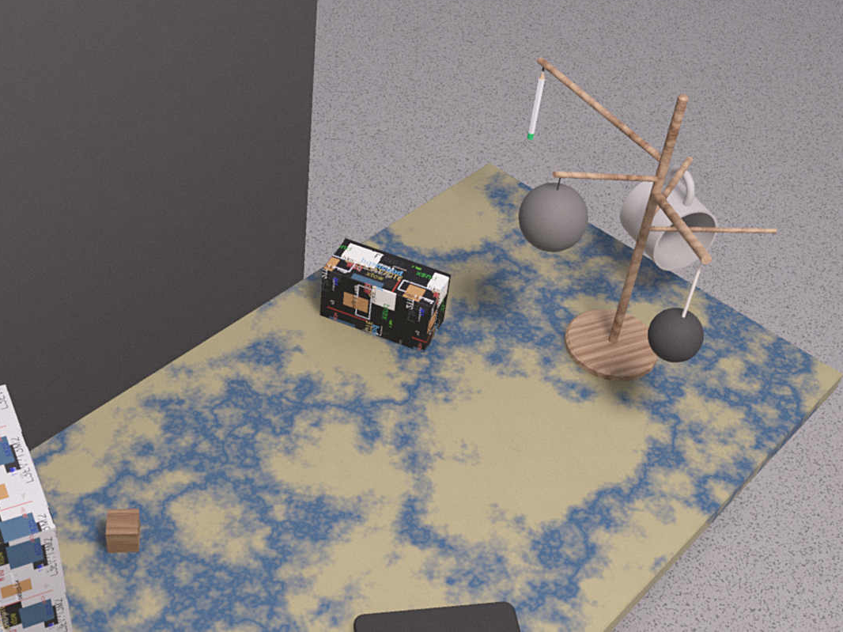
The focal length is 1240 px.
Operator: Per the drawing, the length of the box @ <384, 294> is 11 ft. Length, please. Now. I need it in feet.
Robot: Roughly 0.5 ft. The 11 ft figure must have the wrong number or unit.
